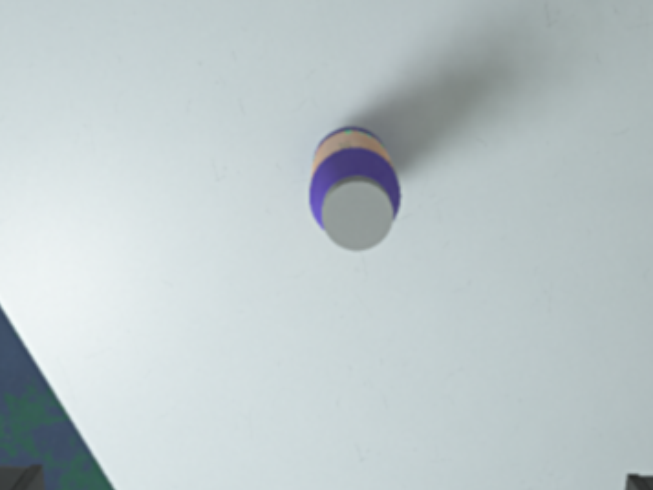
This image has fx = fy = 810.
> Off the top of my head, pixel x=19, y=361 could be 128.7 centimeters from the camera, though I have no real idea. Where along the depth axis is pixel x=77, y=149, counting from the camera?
approx. 46.2 centimeters
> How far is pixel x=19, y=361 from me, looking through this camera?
approx. 141.5 centimeters
